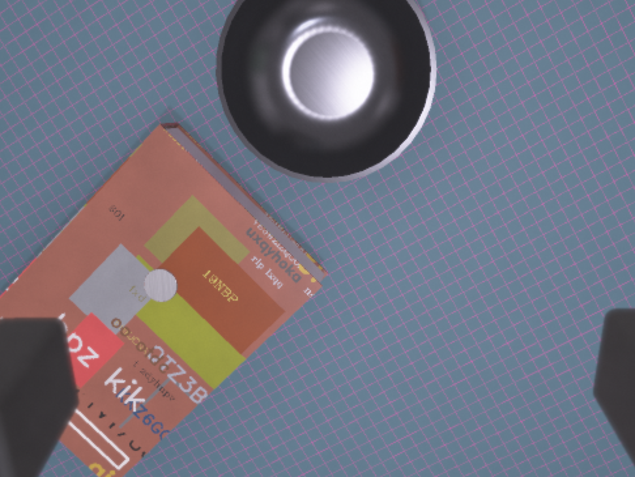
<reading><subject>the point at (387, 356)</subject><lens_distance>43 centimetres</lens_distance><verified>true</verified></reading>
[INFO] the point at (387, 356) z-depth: 43 centimetres
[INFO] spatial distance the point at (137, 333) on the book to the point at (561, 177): 26 centimetres
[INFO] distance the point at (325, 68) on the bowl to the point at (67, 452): 30 centimetres
